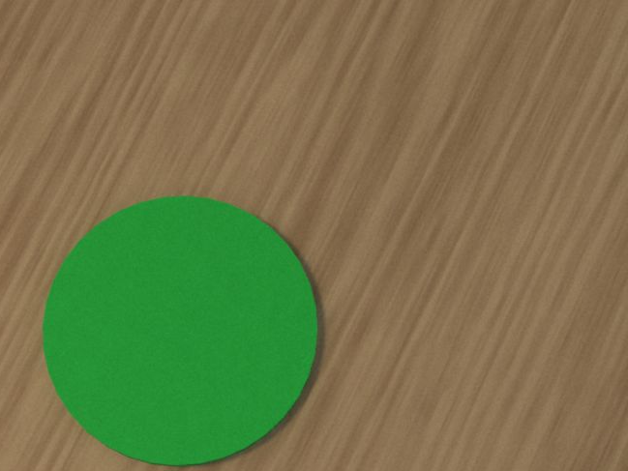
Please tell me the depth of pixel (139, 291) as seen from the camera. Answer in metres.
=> about 0.487 metres
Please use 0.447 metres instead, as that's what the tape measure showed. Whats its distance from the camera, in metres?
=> 0.447 metres
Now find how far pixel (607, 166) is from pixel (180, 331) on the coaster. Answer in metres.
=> about 0.137 metres
